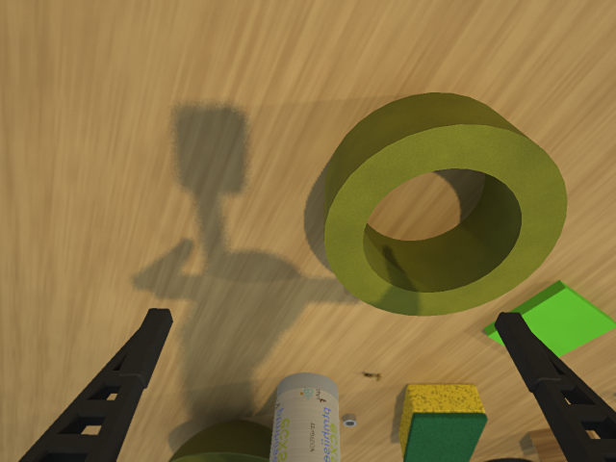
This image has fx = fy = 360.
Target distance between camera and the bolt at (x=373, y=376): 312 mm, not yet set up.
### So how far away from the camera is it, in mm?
324 mm.

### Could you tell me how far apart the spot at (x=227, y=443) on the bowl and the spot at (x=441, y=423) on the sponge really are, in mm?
approx 194 mm

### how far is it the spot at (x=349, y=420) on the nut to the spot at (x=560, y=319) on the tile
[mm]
I'd say 217 mm.

